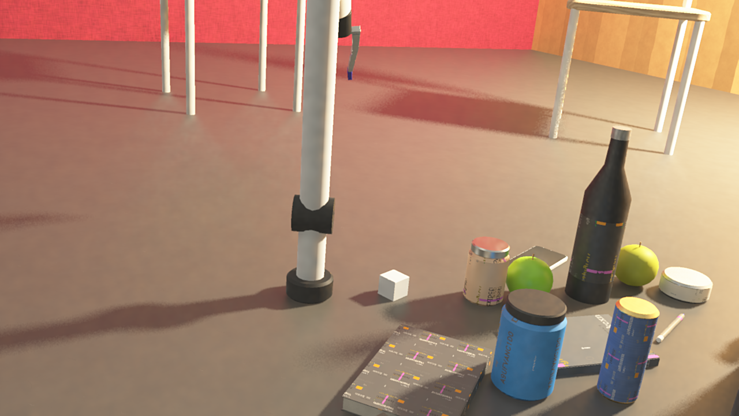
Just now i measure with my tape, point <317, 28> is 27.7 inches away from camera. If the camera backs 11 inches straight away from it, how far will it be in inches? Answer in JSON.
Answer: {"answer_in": 38.7}
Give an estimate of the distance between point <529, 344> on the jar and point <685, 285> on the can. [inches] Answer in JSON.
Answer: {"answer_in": 14.9}
